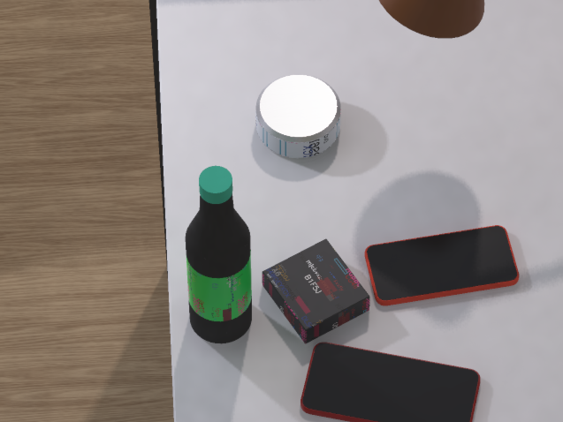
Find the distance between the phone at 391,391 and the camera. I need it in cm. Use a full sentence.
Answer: Relative to the camera, the phone at 391,391 sits at a depth of 256 cm.
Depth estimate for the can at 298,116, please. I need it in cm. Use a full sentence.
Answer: The distance between the lens and the can at 298,116 is 270 cm.
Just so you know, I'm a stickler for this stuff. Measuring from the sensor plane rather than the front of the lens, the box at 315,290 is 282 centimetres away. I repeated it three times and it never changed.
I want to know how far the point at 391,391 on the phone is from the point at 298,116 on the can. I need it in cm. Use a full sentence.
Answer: The vector from the point at 391,391 on the phone to the point at 298,116 on the can has a length of 34 cm.
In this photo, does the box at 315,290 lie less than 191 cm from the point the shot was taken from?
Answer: No.
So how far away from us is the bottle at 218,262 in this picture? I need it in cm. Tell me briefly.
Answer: The depth of the bottle at 218,262 is 269 cm.
